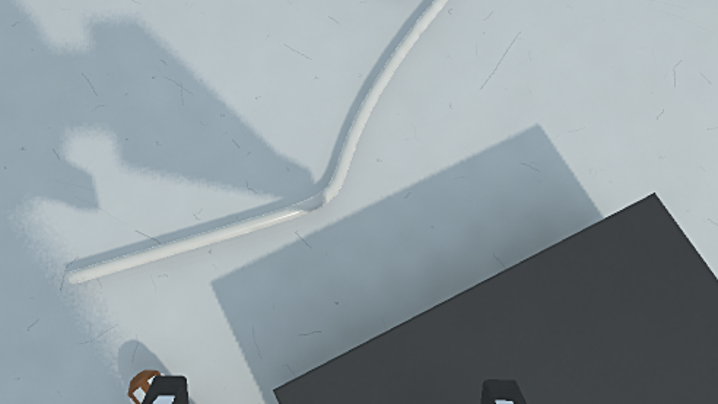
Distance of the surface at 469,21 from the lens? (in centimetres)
Approximately 29.5 cm.
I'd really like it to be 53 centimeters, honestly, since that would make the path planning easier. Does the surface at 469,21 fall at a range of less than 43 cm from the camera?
Yep.
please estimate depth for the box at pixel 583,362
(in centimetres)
Roughly 20.4 cm.
